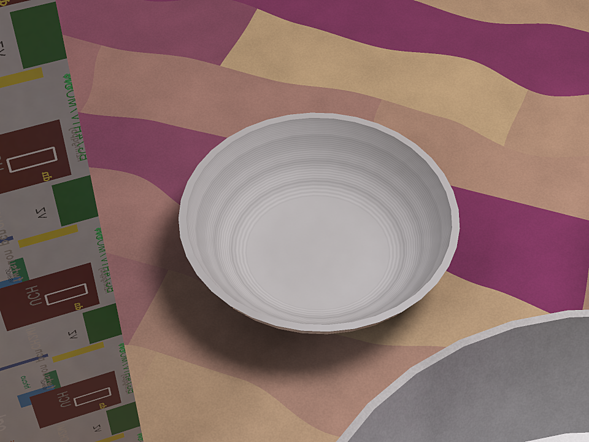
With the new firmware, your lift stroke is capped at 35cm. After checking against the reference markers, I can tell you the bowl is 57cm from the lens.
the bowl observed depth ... 57cm
